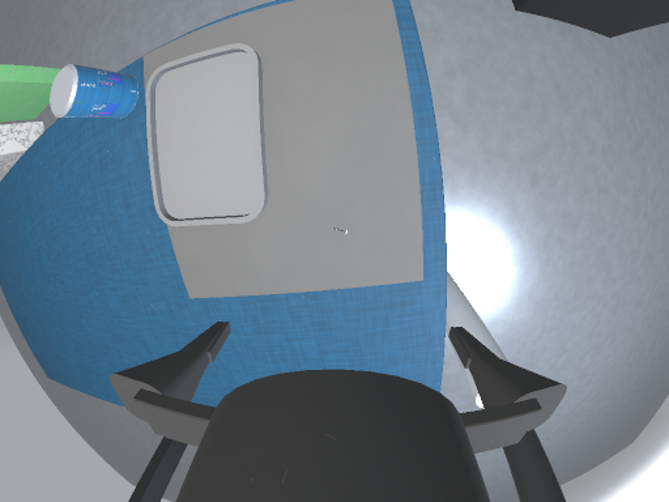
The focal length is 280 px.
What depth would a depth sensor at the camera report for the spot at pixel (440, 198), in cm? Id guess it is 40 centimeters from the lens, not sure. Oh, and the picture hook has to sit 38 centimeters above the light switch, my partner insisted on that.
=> 31.1 centimeters
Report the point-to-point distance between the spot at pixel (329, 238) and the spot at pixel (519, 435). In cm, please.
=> 29.1 centimeters
